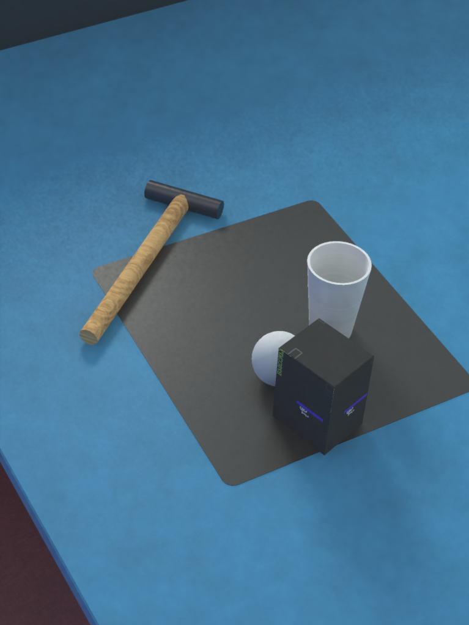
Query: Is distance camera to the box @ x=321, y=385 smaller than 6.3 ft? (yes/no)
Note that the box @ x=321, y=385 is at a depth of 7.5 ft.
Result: No.
